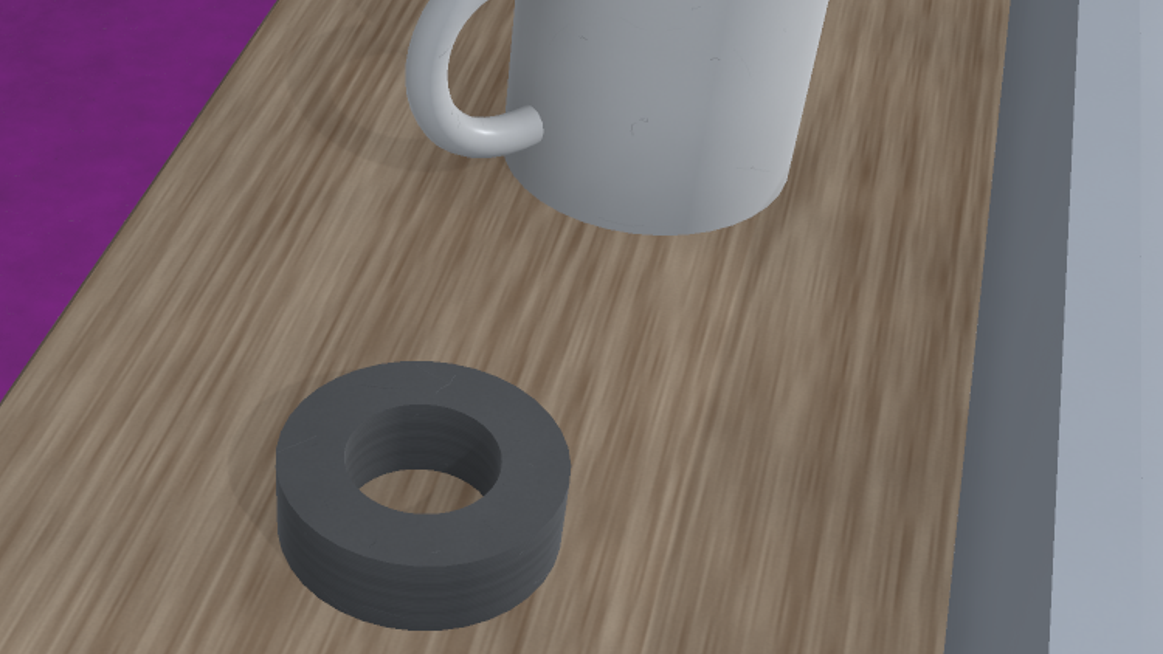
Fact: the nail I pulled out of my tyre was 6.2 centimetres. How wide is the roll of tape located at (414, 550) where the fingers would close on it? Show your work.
Distance ≈ 33.7 cm
Opposite edges: (276, 495), (566, 495)
Span in the image = 566 − 276 = 290 px
Focal length ≈ 1700 px
Actual span = distance × span in the image / focal length = 33.7 × 290 / 1700 = 5.7 cm
